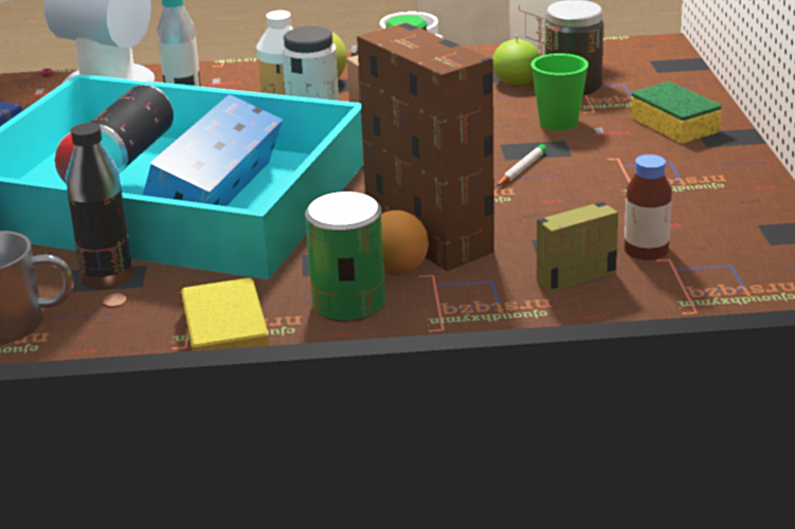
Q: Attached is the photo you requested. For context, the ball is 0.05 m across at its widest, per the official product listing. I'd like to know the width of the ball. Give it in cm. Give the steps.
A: Physical size = 5.0 cm (from the question)
Answer: 5.0 cm
